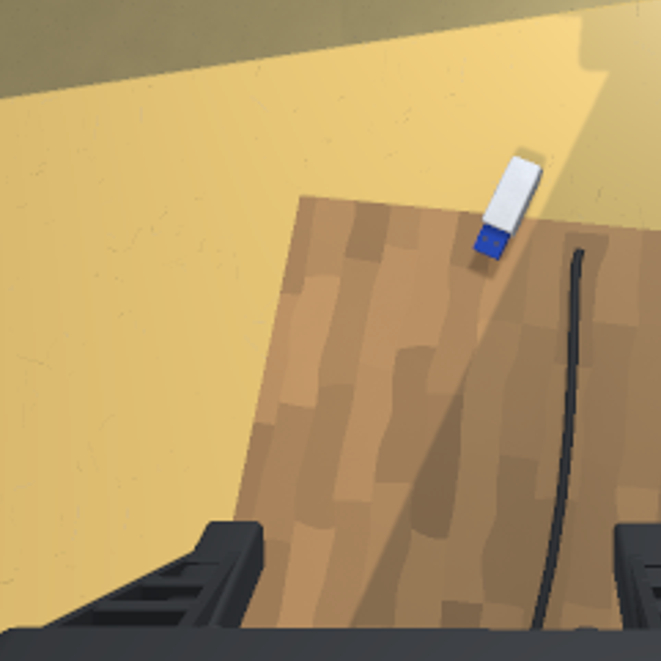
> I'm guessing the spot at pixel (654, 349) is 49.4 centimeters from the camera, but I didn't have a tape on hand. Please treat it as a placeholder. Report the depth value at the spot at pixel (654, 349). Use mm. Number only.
384
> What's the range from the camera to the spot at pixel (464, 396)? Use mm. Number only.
408
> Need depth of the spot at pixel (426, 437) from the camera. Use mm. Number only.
411
